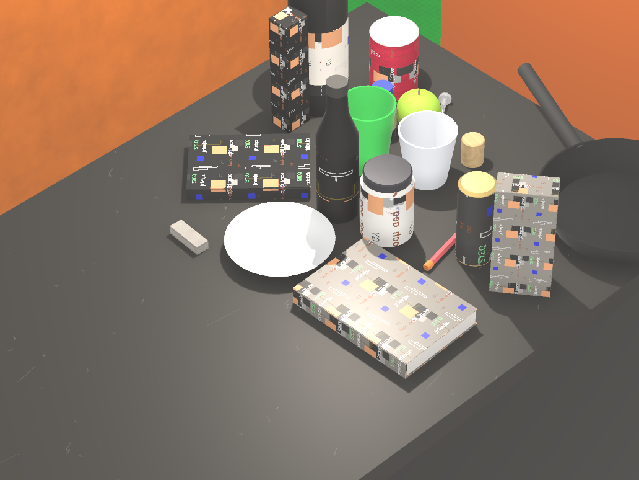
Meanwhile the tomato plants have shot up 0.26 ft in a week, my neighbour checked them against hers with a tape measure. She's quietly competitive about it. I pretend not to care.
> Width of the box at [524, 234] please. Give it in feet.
Probably around 0.3 ft.
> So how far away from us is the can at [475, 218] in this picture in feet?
9.3 ft.
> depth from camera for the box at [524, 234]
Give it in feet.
About 9.1 ft.
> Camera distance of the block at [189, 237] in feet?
It's about 9.7 ft away.
